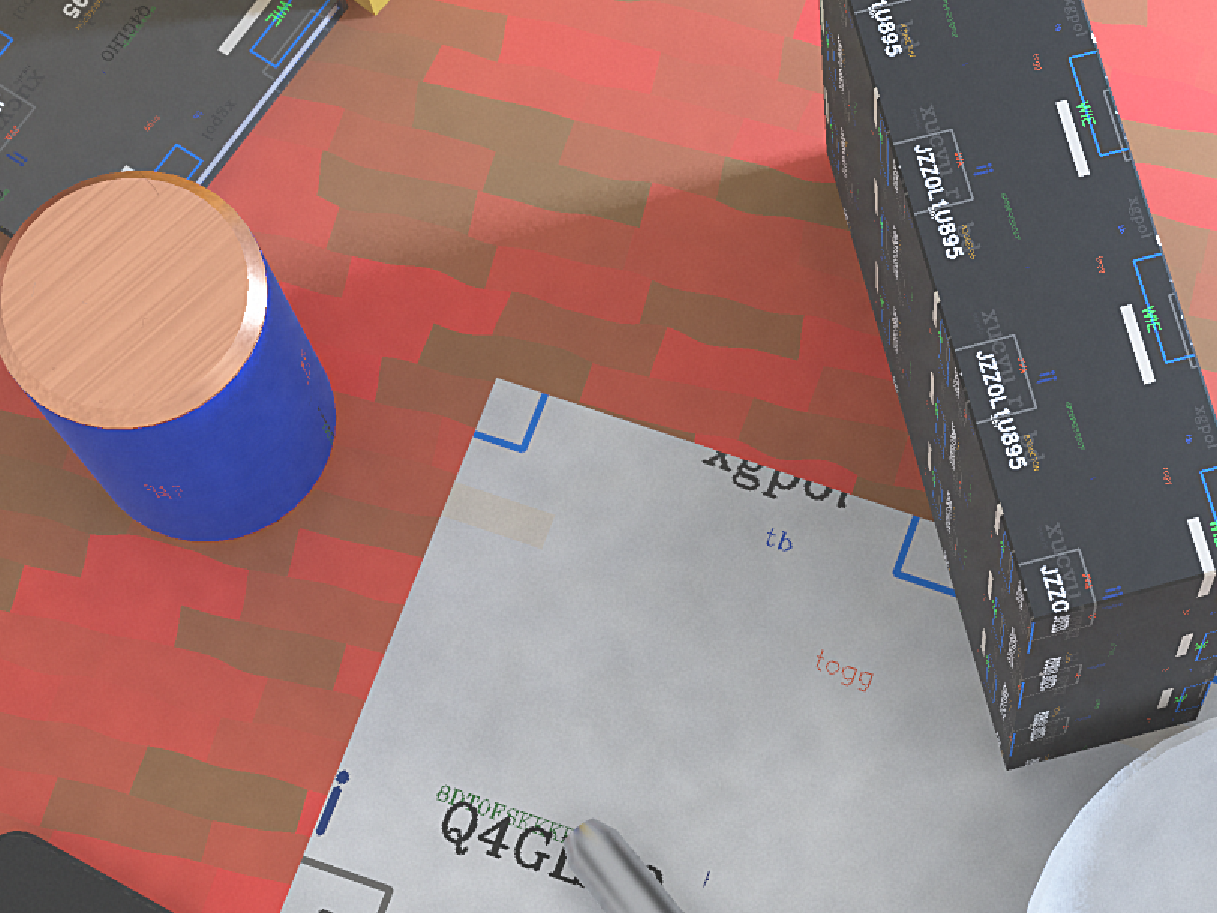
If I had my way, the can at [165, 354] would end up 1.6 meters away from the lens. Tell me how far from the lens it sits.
Somewhere near 0.78 meters.
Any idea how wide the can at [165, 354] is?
Around 0.072 meters across.
